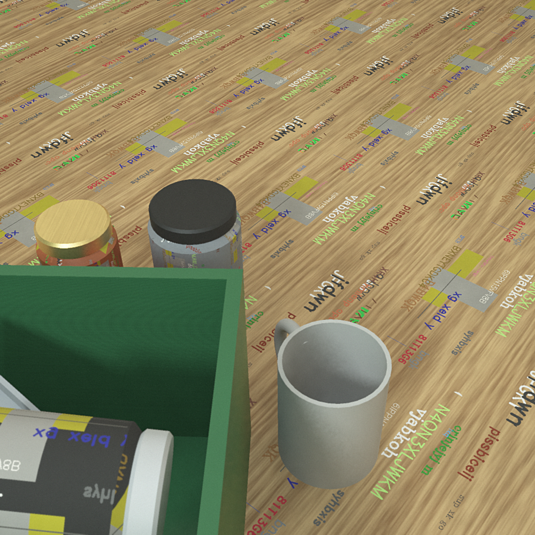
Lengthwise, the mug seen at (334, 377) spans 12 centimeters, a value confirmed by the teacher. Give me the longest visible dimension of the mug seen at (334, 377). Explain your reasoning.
Real span: about 12.0 cm (given)
So the length is 12.0 cm.
